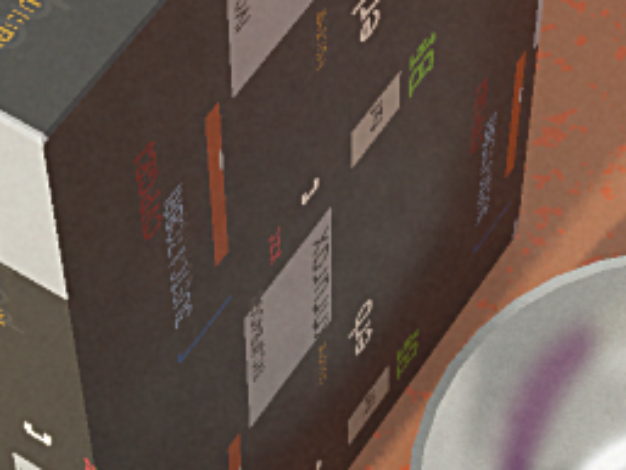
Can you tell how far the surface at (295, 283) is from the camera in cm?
~57.6 centimeters
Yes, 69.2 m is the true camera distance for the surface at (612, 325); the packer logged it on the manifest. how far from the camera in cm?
69.2 m can't be right. It looks like about 69.2 centimeters.
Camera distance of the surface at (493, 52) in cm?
~62.7 centimeters
